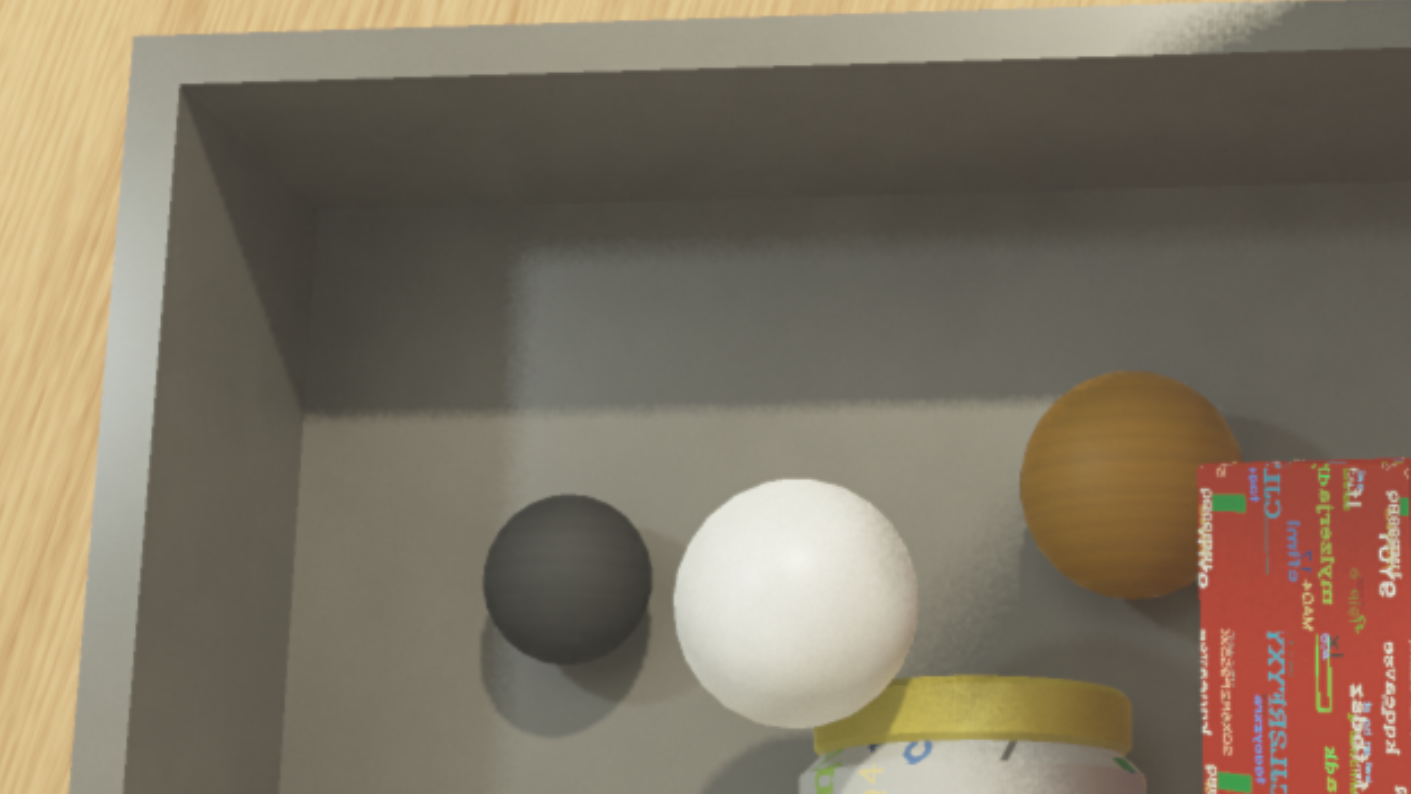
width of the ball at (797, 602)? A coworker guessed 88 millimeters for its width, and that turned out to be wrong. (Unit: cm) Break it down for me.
Distance ≈ 78.6 cm
Edge pixels: (674, 603), (916, 603)
Apparent size = 916 - 674 = 242 px
Focal length ≈ 3440 px
Real size = distance · apparent size / focal length = 78.6 · 242 / 3440 = 5.5 cm
